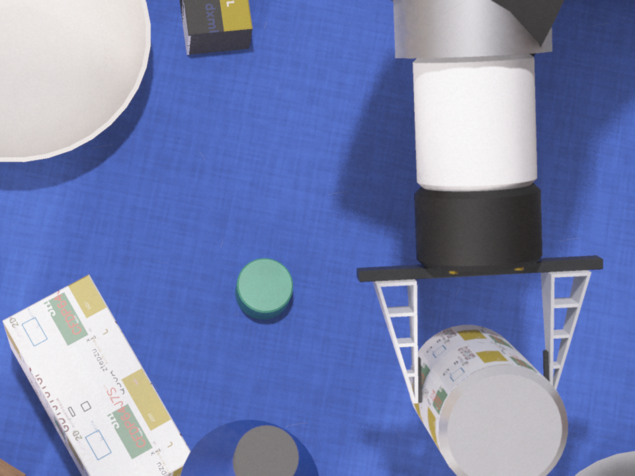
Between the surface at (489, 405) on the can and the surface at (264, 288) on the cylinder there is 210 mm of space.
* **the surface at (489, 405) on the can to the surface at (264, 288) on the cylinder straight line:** 210 mm
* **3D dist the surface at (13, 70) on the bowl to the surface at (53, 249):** 93 mm
